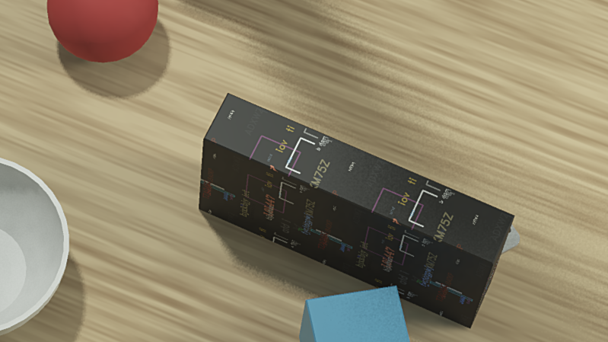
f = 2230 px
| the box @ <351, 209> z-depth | 1.26 m. |
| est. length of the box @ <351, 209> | 0.18 m. |
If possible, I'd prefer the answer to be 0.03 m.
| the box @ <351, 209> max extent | 0.18 m. |
